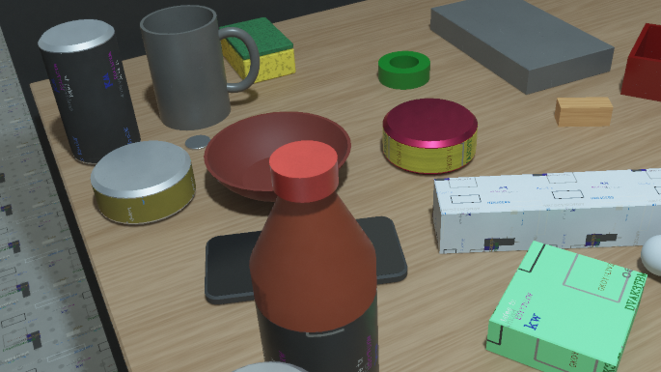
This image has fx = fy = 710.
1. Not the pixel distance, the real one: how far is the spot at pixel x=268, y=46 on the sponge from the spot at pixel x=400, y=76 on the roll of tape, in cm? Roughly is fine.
15 cm.
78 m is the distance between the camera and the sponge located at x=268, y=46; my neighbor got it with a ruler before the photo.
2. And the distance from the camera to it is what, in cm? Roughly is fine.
About 78 cm, going by the photo. Is 78 m a typo?
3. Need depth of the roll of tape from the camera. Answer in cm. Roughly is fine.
75 cm.
